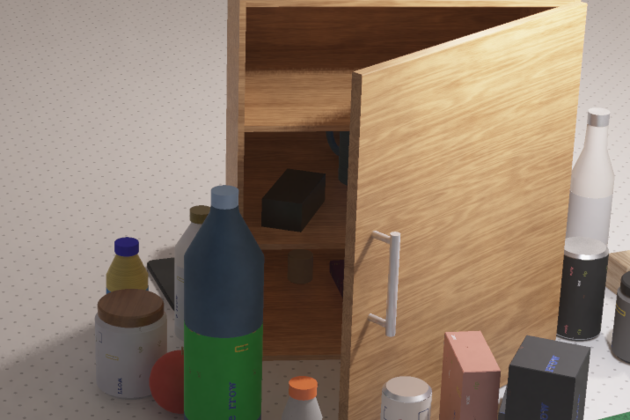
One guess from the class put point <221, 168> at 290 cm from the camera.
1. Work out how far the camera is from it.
276 cm
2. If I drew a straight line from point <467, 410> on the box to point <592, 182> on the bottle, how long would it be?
65 cm
